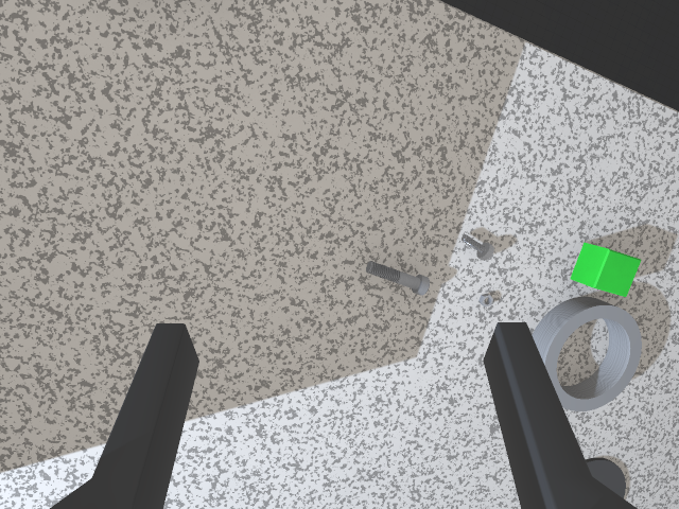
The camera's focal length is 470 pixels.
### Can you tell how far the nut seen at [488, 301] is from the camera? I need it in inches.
About 15.6 in.

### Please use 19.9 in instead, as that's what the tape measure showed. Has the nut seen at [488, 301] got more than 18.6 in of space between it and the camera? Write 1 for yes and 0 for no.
1

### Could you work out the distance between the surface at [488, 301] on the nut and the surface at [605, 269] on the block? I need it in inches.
About 4.9 in.

